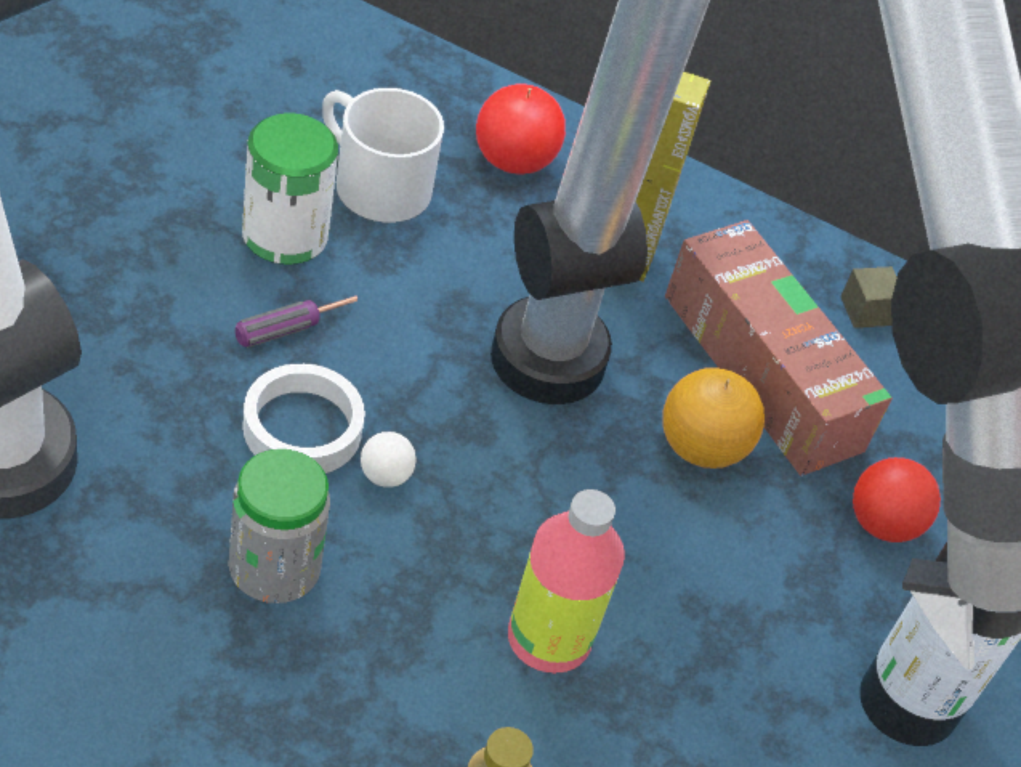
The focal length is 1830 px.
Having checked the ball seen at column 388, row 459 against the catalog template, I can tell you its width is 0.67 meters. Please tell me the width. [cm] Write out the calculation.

0.67 meters can't be right, so I'll go by the picture.
Depth ≈ 140.9 cm
Edges: (361, 459), (414, 459)
Size in pixels = 414 − 361 = 53 px
Physical size = depth × size in pixels ÷ focal length = 140.9 × 53 ÷ 1830 = 4.1 cm
